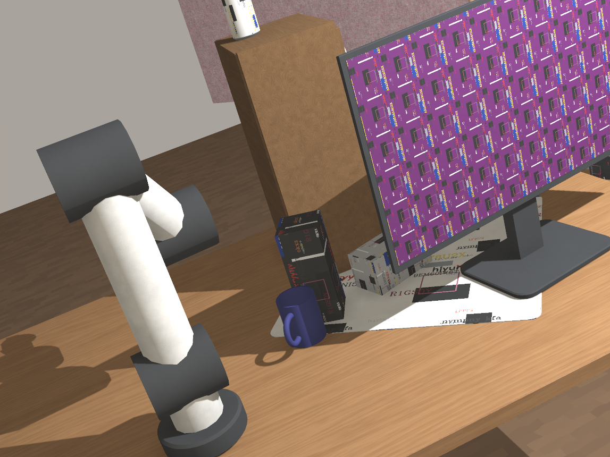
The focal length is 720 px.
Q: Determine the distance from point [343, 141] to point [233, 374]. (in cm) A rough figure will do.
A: 46
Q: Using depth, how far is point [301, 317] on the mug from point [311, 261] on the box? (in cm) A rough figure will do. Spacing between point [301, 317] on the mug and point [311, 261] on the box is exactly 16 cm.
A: 16
